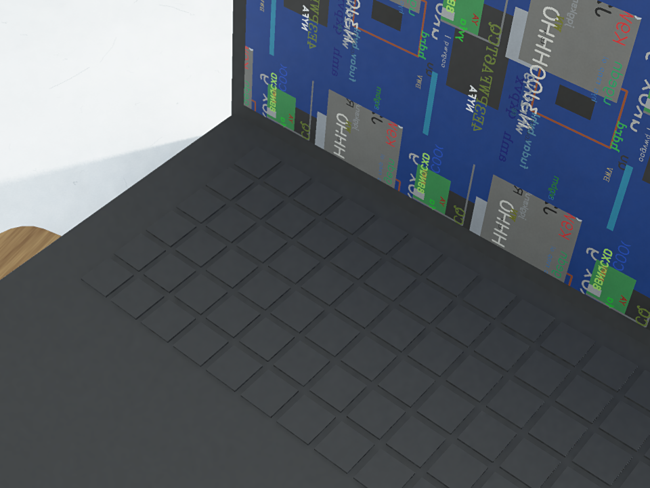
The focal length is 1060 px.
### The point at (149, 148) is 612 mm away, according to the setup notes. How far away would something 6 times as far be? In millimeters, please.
3672 mm

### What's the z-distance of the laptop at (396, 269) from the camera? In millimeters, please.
522 mm

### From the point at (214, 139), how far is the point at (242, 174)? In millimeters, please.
35 mm

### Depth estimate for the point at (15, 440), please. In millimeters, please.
459 mm

